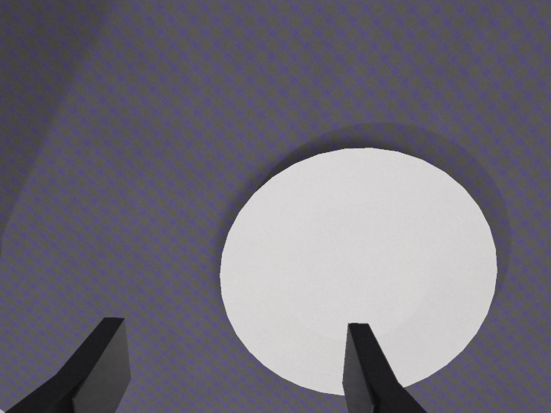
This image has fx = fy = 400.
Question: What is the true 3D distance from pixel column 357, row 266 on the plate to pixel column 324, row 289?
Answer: 3.9 cm

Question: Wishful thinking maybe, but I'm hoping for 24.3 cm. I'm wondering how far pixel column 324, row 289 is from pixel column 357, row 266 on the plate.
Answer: 3.9 cm

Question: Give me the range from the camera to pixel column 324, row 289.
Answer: 37.8 cm

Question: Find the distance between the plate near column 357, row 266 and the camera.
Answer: 37 cm

